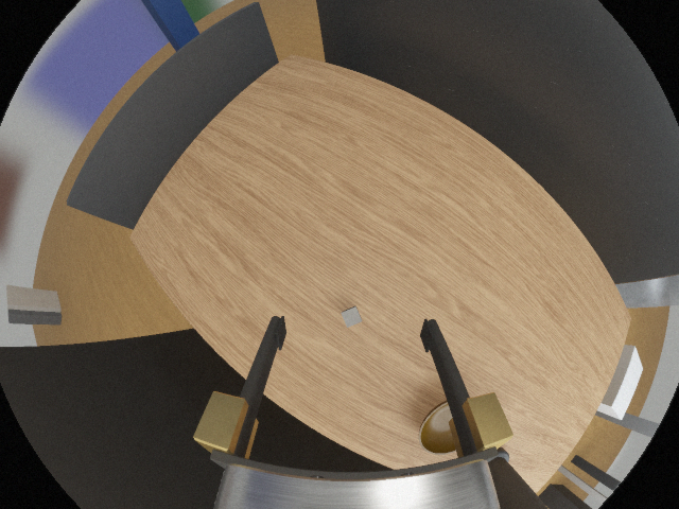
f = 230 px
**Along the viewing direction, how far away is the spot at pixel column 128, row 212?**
~350 millimetres.

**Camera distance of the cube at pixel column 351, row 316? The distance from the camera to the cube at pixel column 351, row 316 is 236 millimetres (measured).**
236 millimetres.

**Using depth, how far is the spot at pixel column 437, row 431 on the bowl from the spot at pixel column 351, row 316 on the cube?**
~205 millimetres.

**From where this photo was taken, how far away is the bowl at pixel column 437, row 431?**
~214 millimetres.

